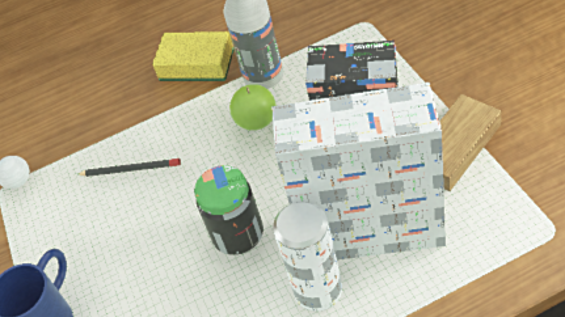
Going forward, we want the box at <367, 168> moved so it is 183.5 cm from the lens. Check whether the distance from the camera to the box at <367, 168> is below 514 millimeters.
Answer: no
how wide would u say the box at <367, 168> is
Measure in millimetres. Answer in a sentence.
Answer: The physical width of the box at <367, 168> comes out to 154 millimeters.
